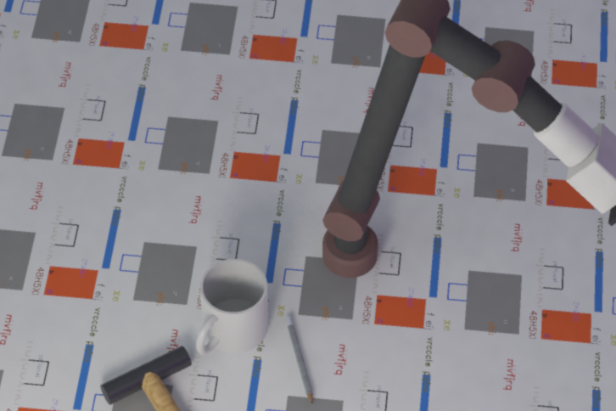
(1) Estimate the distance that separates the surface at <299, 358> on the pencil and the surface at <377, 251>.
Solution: 0.18m
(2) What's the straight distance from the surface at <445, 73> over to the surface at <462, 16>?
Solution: 0.11m
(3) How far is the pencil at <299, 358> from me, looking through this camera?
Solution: 2.41m
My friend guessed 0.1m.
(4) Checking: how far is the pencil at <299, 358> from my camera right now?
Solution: 2.41m
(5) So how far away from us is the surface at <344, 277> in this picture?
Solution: 2.48m
